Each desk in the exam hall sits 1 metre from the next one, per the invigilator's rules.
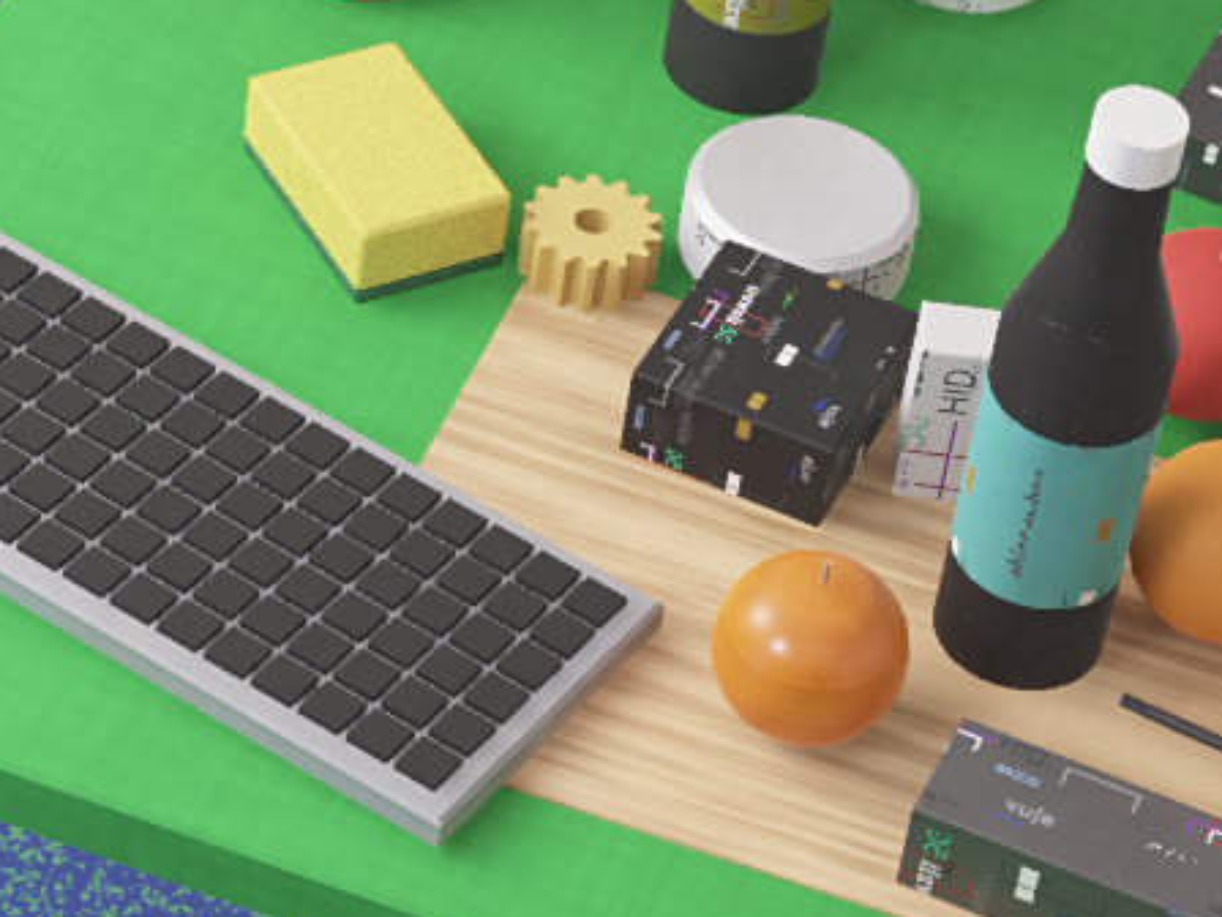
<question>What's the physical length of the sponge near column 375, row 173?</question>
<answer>approx. 0.1 metres</answer>
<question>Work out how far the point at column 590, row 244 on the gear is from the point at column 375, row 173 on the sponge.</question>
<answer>approx. 0.08 metres</answer>
